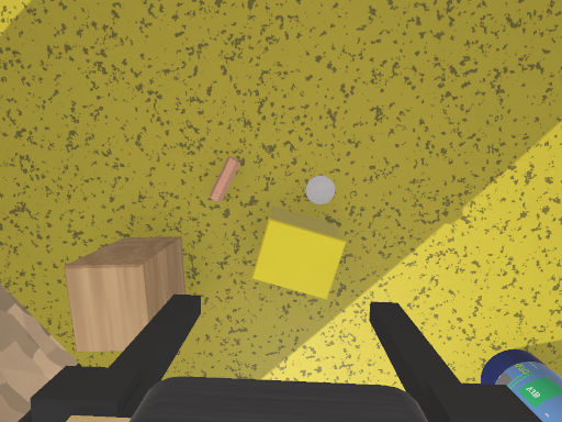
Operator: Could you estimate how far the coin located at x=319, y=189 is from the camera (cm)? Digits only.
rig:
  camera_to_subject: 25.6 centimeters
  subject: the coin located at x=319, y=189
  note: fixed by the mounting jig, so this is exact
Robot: 25.6
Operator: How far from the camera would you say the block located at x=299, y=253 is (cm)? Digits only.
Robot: 20.8
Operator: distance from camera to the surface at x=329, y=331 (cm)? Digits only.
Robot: 27.9
